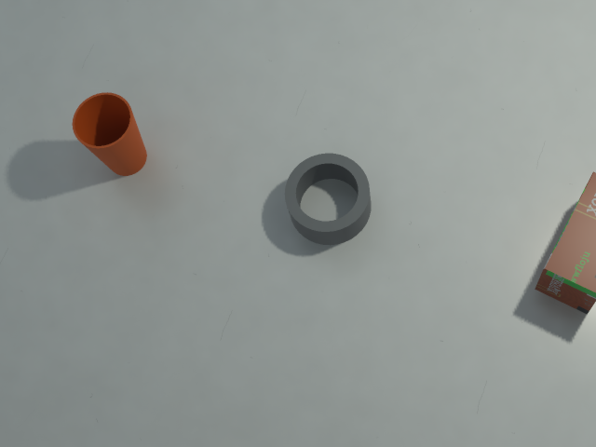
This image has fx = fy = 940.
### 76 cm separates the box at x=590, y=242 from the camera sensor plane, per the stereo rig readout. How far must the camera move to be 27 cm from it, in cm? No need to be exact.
49 cm

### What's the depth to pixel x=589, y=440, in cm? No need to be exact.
approximately 76 cm

